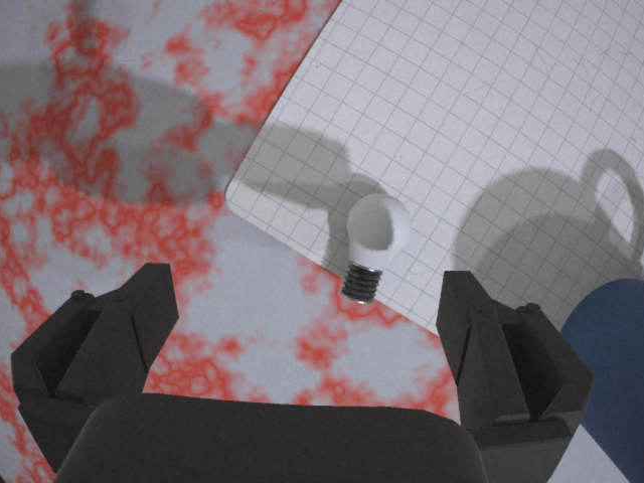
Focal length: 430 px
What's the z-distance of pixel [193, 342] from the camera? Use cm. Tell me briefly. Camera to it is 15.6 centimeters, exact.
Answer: According to the information above, 15.6 centimeters.
